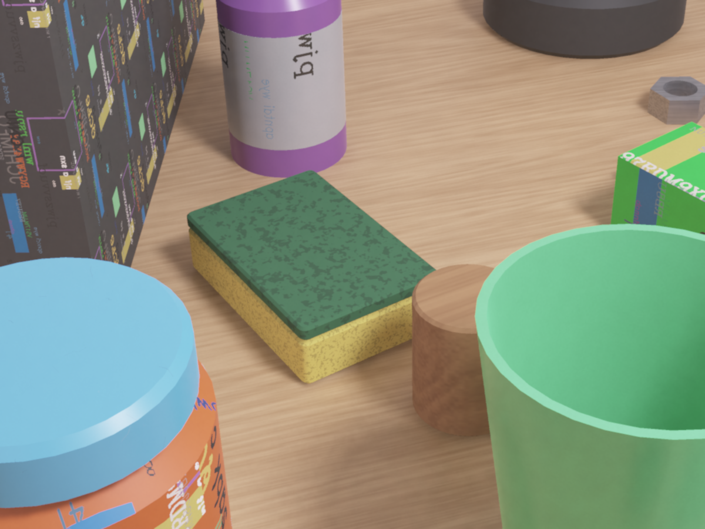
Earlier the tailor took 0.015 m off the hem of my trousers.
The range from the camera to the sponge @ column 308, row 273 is 0.468 m.
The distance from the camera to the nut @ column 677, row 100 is 0.6 m.
